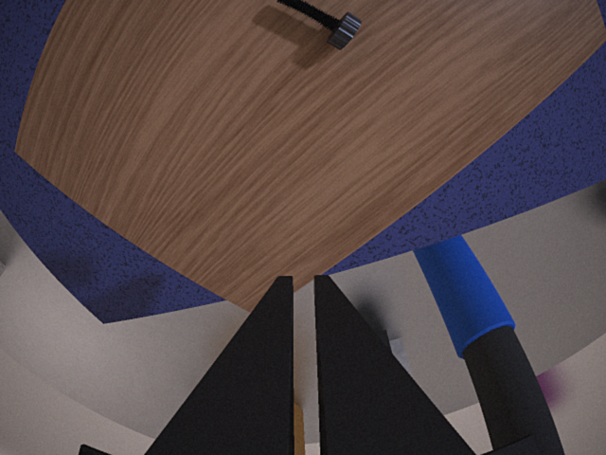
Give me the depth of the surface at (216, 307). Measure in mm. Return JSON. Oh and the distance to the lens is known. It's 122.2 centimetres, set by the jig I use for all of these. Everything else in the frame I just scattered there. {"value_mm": 1222}
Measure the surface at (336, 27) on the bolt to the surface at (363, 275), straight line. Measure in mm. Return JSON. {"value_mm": 1082}
